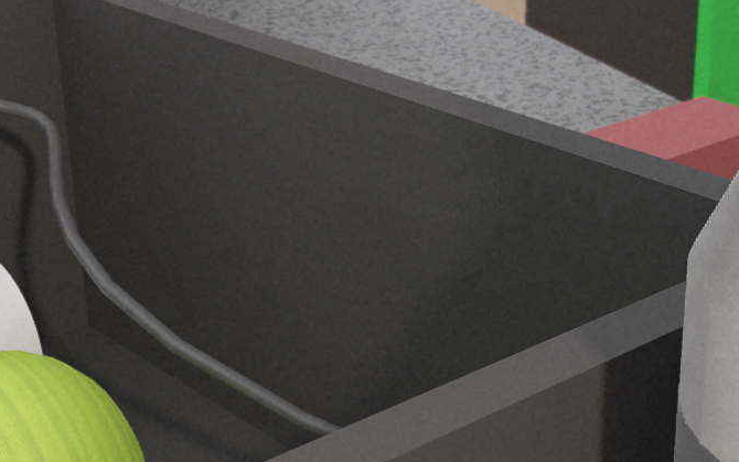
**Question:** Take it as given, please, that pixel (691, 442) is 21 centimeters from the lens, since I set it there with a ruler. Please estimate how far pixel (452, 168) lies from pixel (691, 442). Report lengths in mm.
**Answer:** 153

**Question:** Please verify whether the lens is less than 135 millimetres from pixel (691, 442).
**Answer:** nope

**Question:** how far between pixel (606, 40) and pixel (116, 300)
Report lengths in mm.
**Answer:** 2904

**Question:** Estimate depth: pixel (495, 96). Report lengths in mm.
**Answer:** 762

